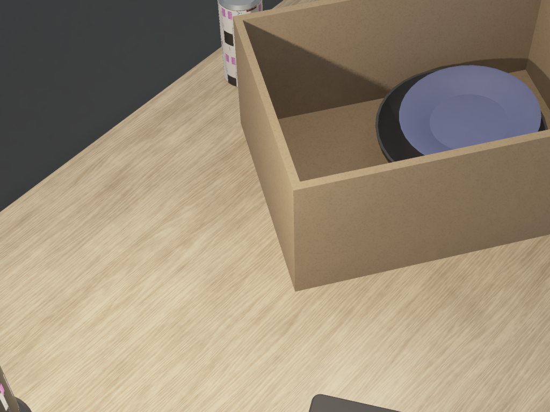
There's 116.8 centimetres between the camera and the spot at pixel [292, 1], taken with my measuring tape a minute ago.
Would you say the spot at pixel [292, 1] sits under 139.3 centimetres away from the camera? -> yes
